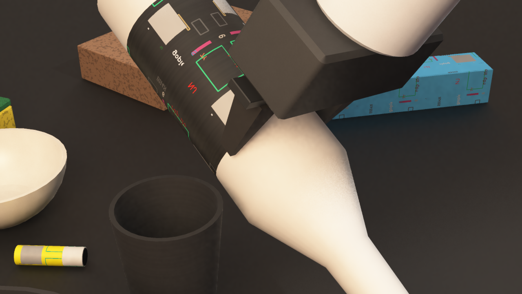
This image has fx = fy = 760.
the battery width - 0.5 in
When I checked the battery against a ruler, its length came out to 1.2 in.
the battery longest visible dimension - 1.2 in
